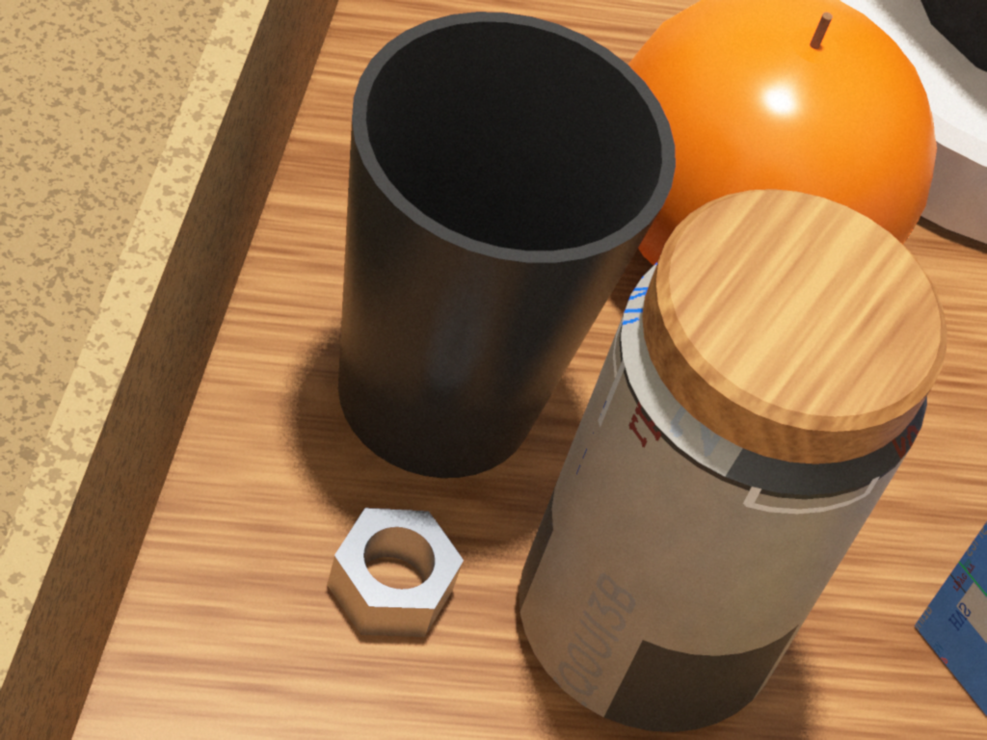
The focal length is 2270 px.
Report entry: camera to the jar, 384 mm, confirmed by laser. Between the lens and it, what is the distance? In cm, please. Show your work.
Depth ≈ 38.4 cm (your figure)
So the depth is 38.4 cm.
